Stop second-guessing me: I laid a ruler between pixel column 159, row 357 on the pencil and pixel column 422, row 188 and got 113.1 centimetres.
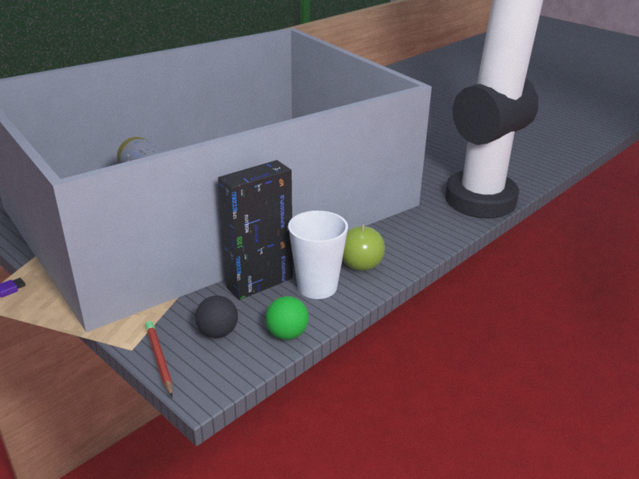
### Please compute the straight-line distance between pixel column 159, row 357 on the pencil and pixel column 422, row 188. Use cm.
113.1 centimetres

